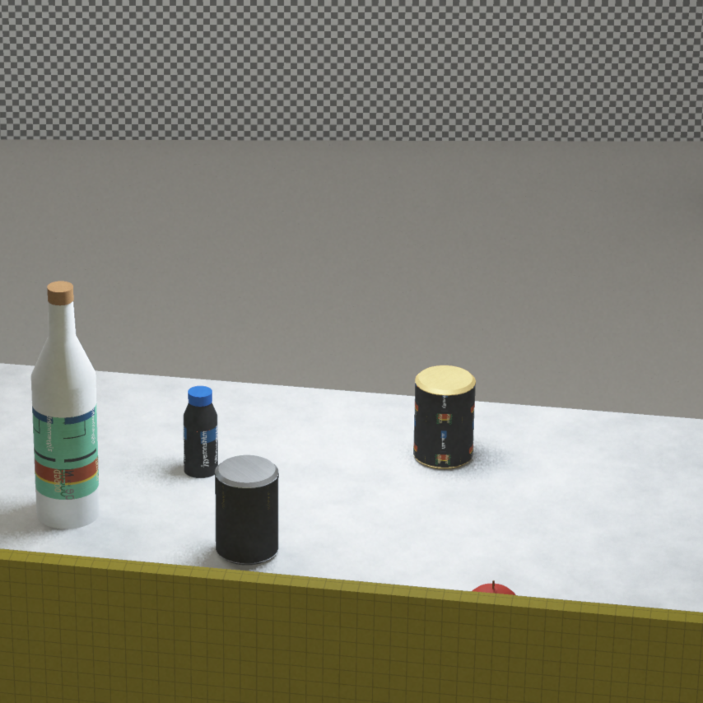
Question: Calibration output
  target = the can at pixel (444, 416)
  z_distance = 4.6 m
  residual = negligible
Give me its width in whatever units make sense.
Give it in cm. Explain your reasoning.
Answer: Depth = 460.0 cm (given)
Endpoints: (414, 416), (473, 418)
Size in the image = sqrt((473 - 414)^2 + (418 - 416)^2) = 59 px
Focal length: about 2920 px
True size = depth * size in the image / focal length = 460.0 * 59 / 2920 = 9.3 cm
